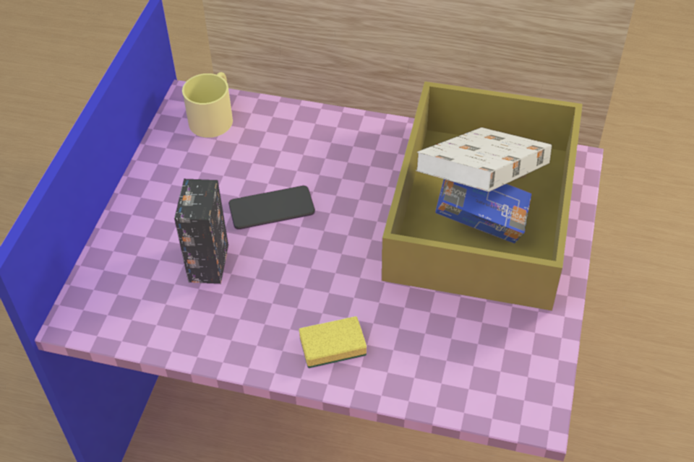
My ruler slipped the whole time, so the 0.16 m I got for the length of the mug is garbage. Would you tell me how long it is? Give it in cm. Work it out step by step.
Distance: about 201.6 cm
Edges: (202, 74), (213, 136)
Apparent size = sqrt((213 - 202)^2 + (136 - 74)^2) = 63 px
Focal length: about 1010 px
True size = distance * apparent size / focal length = 201.6 * 63 / 1010 = 12.6 cm
